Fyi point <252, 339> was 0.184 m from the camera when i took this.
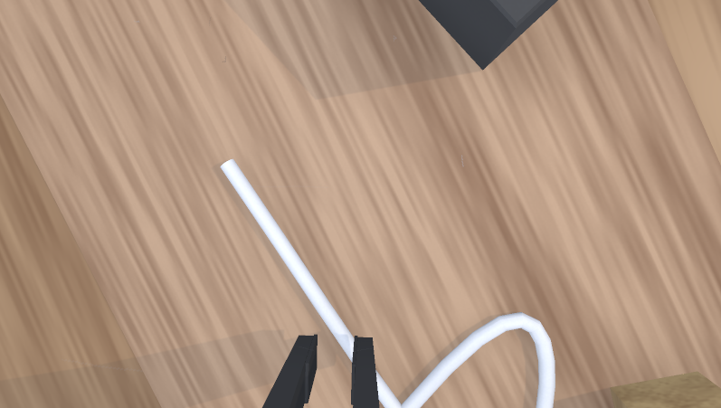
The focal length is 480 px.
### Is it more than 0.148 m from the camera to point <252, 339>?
Yes

